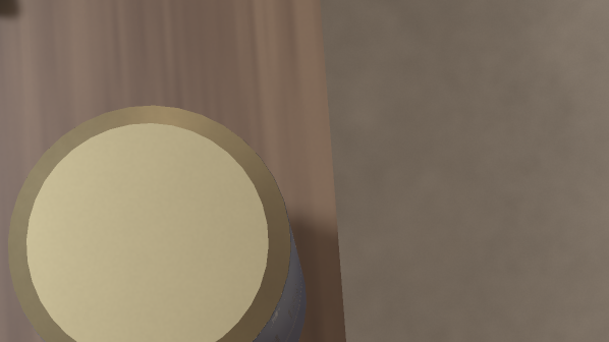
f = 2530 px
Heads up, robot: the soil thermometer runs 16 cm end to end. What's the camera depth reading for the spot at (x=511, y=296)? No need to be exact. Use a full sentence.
Relative to the camera, the spot at (x=511, y=296) sits at a depth of 141 cm.
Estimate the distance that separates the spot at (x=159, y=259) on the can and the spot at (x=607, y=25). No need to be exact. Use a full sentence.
The segment joining the spot at (x=159, y=259) on the can and the spot at (x=607, y=25) has a length of 98 cm.
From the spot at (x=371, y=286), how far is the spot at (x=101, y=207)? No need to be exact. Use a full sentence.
As the crow flies, the spot at (x=371, y=286) to the spot at (x=101, y=207) is 95 cm.
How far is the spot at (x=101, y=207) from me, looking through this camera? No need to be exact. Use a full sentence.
Along the camera's viewing axis, the spot at (x=101, y=207) is 47 cm out.
